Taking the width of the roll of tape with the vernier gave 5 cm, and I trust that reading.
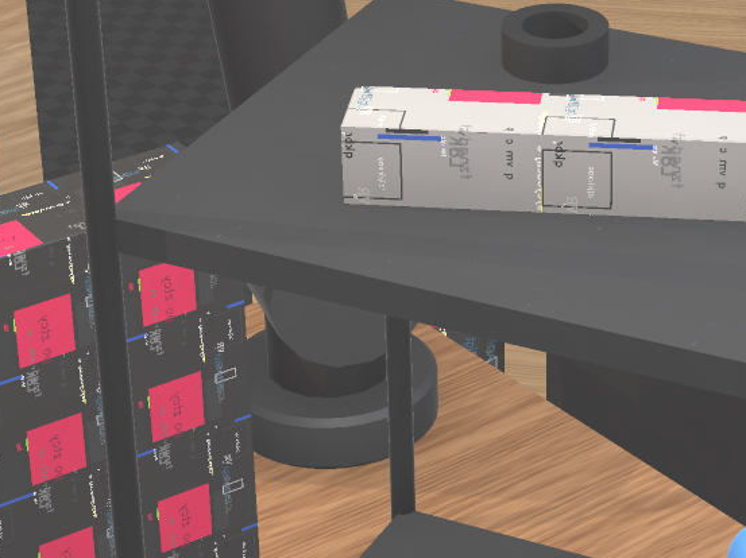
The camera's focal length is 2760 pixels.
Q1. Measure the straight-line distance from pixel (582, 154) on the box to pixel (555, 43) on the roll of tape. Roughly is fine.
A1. It comes to 14 cm.

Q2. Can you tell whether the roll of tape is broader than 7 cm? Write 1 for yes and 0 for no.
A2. 0

